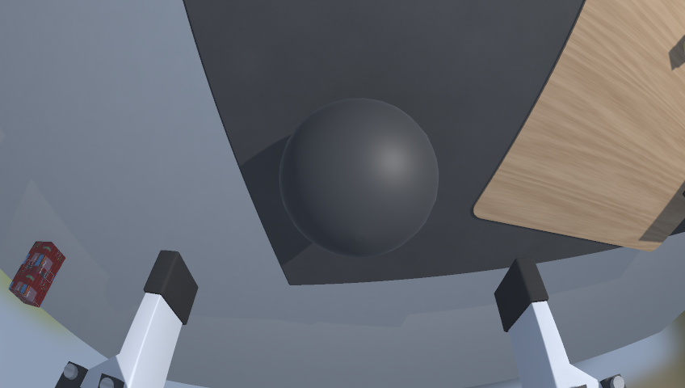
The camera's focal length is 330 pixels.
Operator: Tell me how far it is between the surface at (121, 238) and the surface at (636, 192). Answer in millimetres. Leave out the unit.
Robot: 2163
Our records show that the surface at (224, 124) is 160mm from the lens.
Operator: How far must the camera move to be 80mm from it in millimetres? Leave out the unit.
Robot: 80
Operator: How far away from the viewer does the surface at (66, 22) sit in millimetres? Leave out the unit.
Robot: 827
